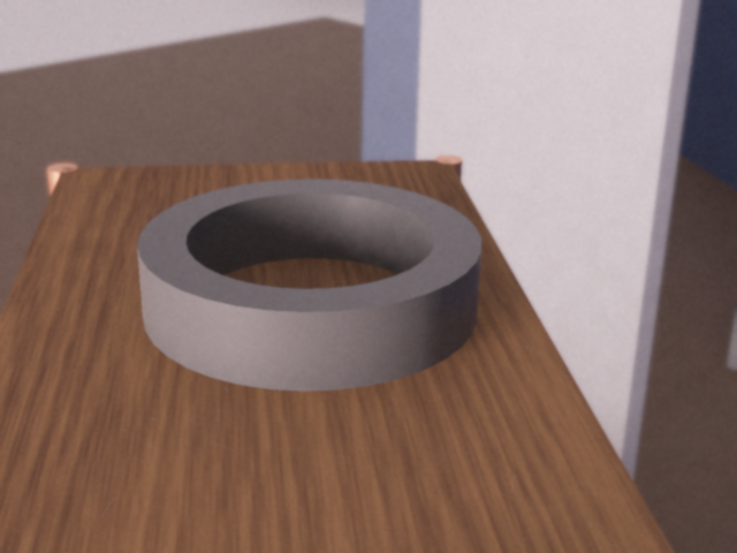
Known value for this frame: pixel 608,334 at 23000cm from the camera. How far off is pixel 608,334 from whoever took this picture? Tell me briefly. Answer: It looks closer to 139cm, so I'd double-check that 23000cm.
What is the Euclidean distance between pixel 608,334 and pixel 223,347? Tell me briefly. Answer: Around 114.4cm, point to point.
